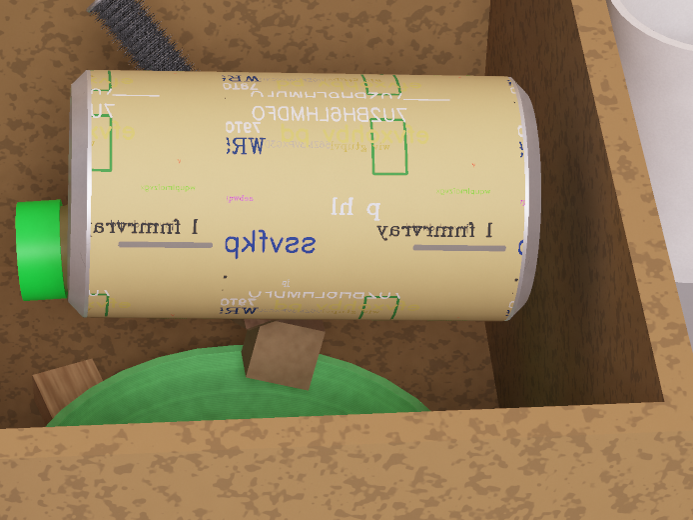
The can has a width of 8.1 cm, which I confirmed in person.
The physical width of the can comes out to 8.1 cm.
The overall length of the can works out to 15.2 cm.
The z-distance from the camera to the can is 88 cm.
